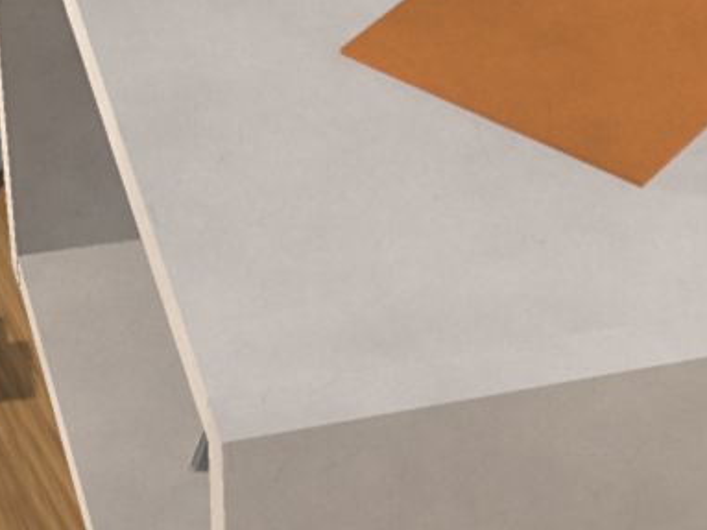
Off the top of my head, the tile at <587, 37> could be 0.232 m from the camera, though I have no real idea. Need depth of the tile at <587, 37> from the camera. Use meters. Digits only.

0.919

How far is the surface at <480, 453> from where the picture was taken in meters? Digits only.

0.812

